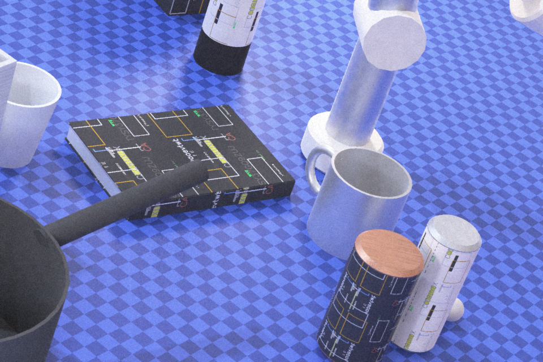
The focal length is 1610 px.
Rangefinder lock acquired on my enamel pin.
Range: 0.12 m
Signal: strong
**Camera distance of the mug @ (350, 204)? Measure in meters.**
1.59

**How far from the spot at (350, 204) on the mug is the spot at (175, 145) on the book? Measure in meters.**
0.2

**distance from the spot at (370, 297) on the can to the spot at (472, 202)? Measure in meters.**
0.38

